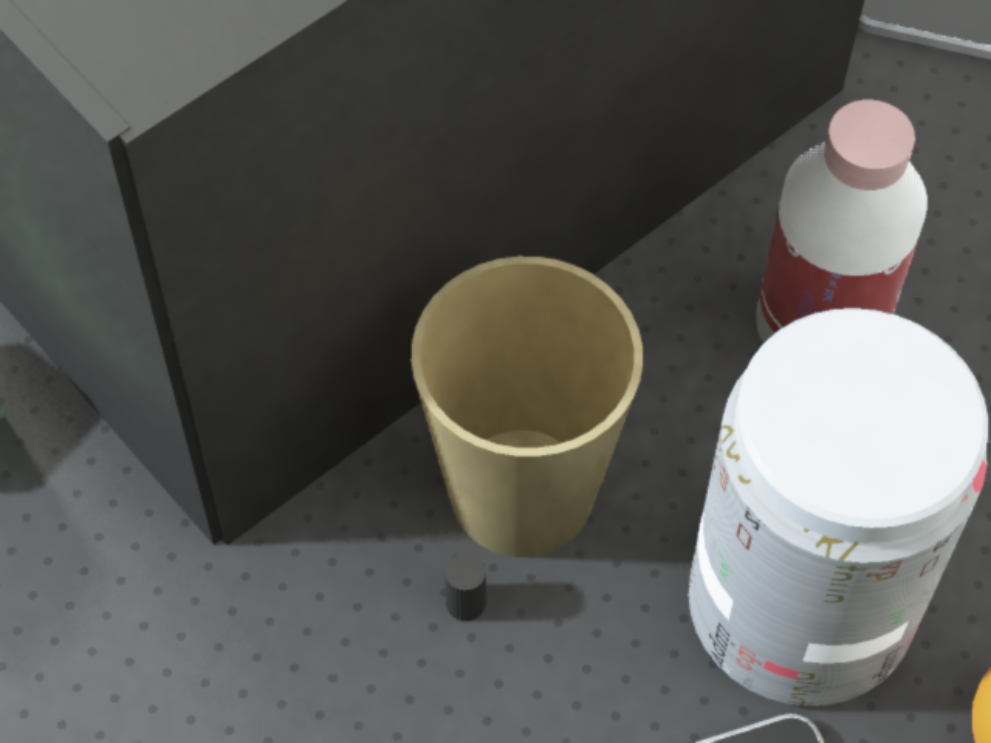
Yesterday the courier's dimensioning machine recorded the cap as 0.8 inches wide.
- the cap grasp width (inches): 0.8
